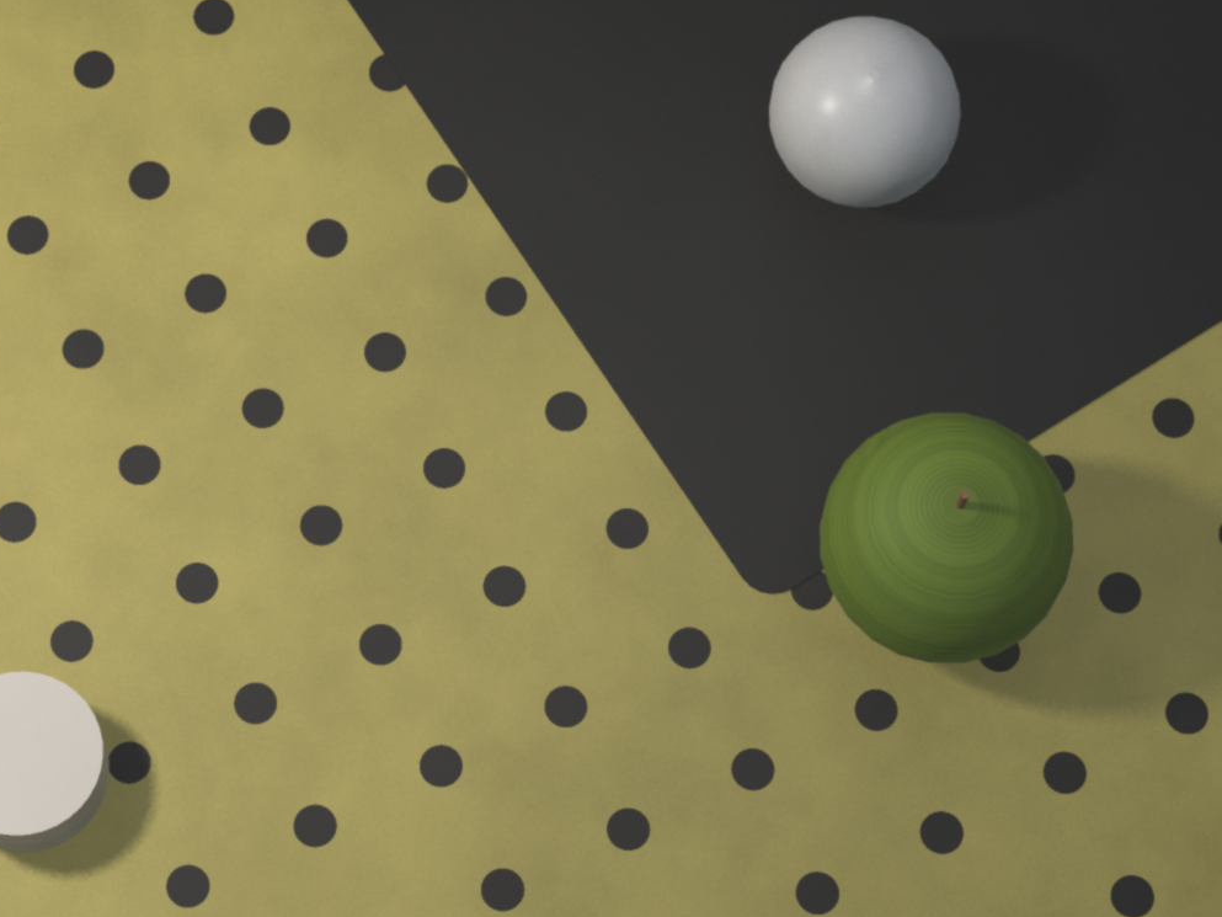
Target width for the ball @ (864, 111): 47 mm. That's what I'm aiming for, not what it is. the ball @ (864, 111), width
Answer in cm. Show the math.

Depth ~ 119.8 cm
Opposite edges: (771, 95), (958, 128)
Span in the image = sqrt((958 - 771)**2 + (128 - 95)**2) = 190 px
Focal length ~ 4050 px
Actual span = depth * span in the image / focal length = 119.8 * 190 / 4050 = 5.6 cm
